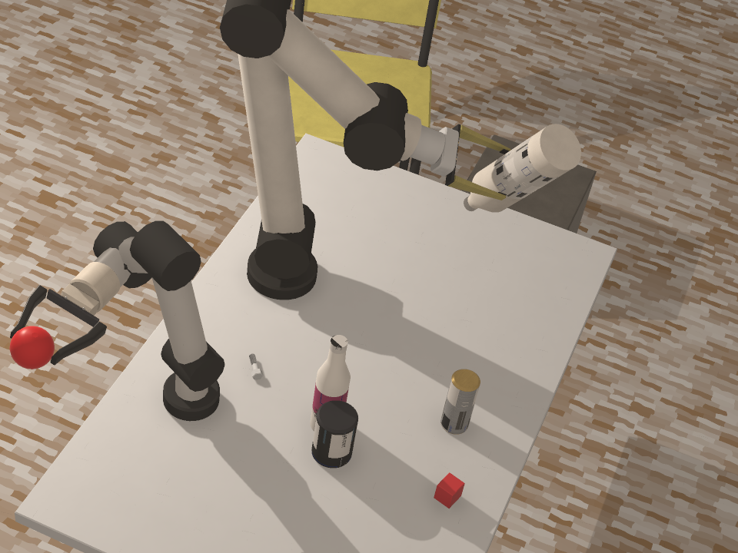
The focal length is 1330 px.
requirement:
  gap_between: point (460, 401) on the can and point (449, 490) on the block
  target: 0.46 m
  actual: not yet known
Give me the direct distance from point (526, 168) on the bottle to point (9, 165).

2.22 m.

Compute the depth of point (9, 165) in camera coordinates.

4.12 m.

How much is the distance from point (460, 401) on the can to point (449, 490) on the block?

0.17 m.

